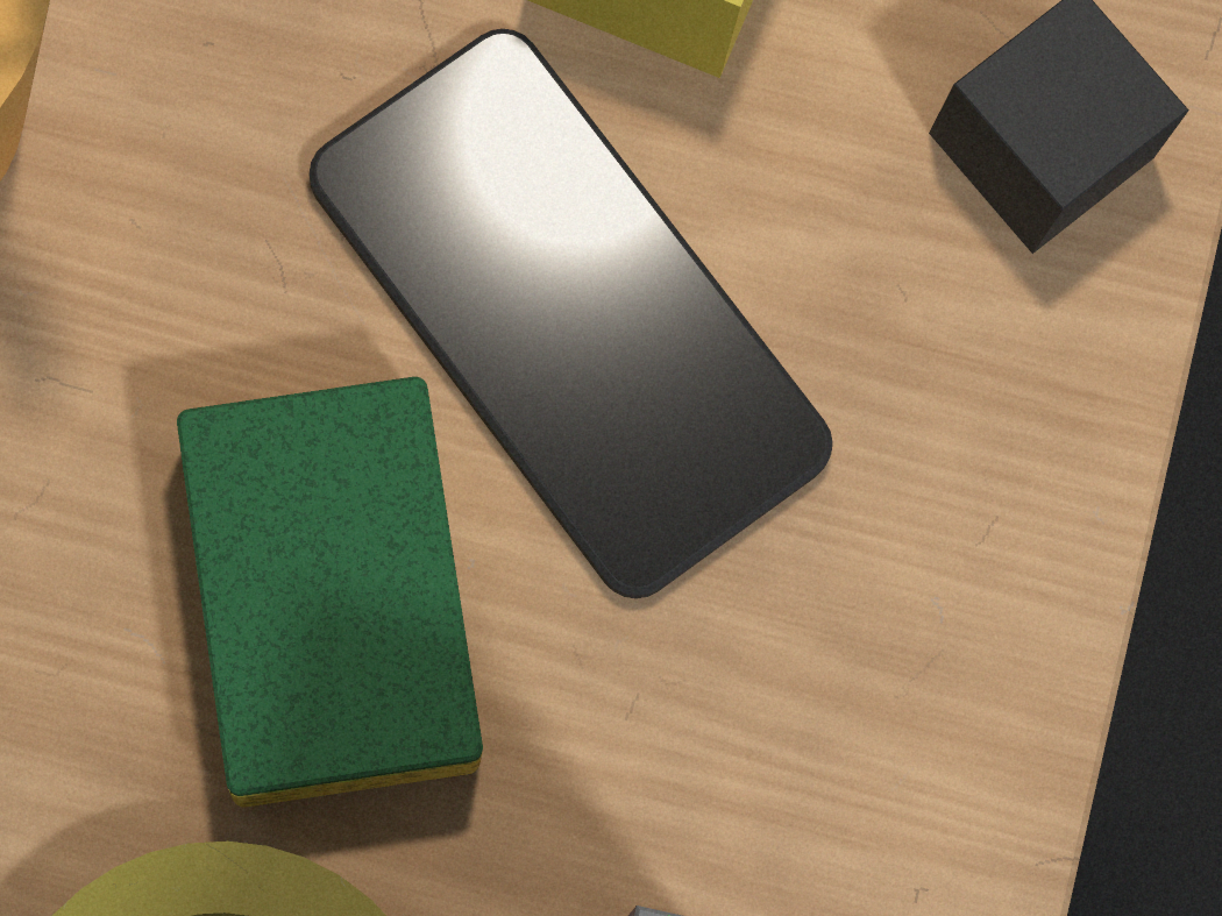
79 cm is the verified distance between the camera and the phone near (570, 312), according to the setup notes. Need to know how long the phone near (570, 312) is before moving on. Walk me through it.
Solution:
Distance = 79.0 cm (from the question)
Edge pixels: (404, 88), (737, 532)
Apparent span = √((737 - 404)² + (532 - 88)²) = 555 px
Focal length ≈ 3450 px
Actual span = distance · apparent span / focal length = 79.0 · 555 / 3450 = 12.7 cm
